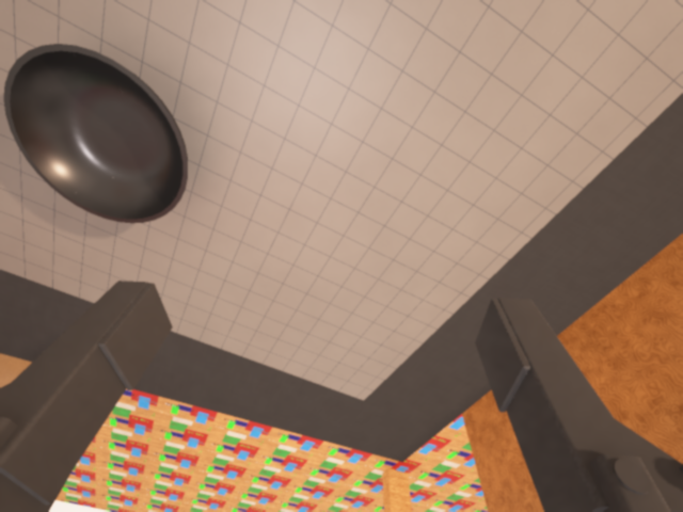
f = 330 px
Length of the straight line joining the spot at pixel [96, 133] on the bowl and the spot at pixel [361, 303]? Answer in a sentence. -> The distance from the spot at pixel [96, 133] on the bowl to the spot at pixel [361, 303] is 222mm.
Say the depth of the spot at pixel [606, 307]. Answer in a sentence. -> In camera coordinates, the spot at pixel [606, 307] has a depth of 399mm.
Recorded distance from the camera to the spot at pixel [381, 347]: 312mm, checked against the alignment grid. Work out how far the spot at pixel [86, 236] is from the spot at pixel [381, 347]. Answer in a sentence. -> The Euclidean distance from the spot at pixel [86, 236] to the spot at pixel [381, 347] measures 266mm.
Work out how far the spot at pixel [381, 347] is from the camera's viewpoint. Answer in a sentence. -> Measured from the camera, the spot at pixel [381, 347] is 312mm away.
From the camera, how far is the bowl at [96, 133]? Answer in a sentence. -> The range from the camera to the bowl at [96, 133] is 207mm.
